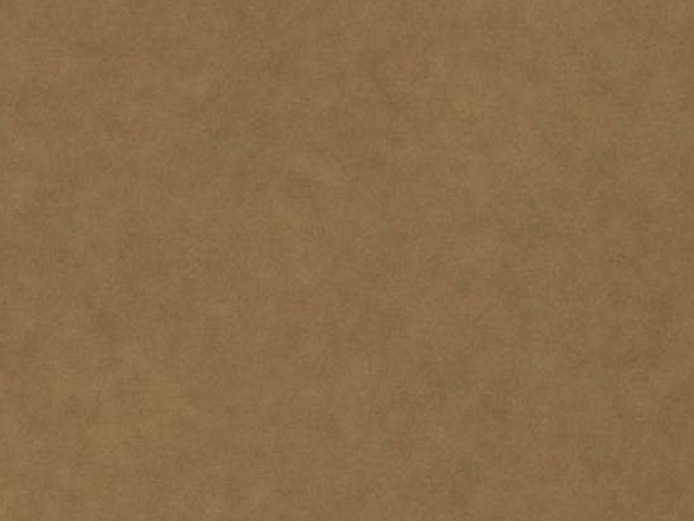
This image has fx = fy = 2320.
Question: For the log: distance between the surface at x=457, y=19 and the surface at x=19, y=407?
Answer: 89 mm

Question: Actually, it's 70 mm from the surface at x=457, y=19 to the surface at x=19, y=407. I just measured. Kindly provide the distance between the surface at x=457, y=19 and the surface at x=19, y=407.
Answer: 70 mm

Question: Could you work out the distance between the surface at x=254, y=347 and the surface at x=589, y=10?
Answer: 61 mm

